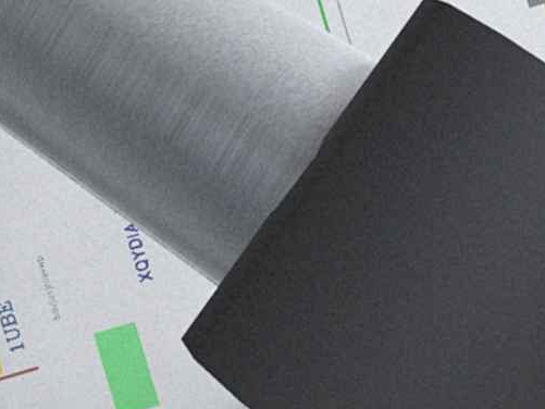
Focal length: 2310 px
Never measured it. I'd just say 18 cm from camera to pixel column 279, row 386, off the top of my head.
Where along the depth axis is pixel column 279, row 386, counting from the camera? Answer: Roughly 54.9 cm.
